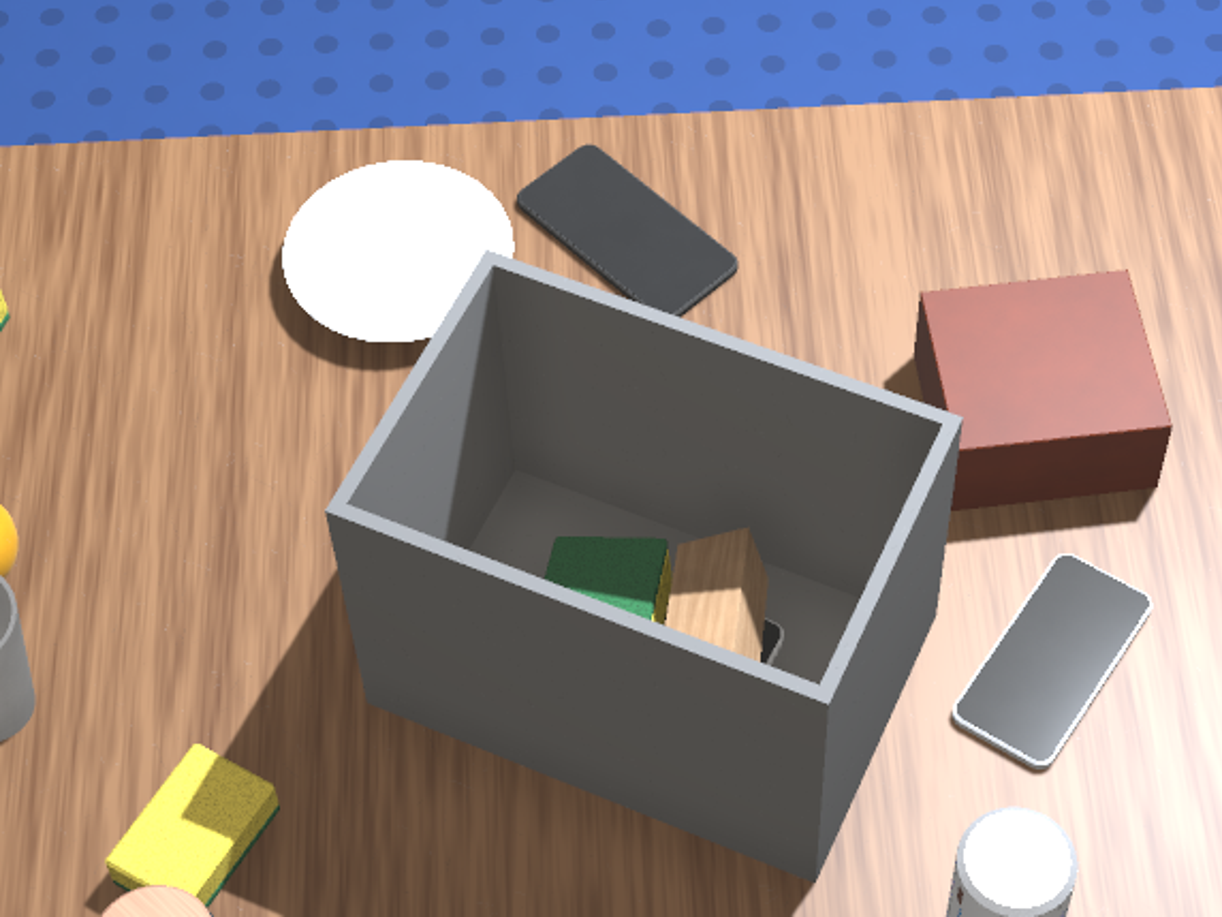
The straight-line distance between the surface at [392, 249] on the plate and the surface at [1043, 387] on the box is 0.47 metres.
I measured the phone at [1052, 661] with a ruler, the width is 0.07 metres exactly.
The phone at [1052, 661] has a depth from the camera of 1.68 metres.
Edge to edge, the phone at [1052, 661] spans 0.07 metres.
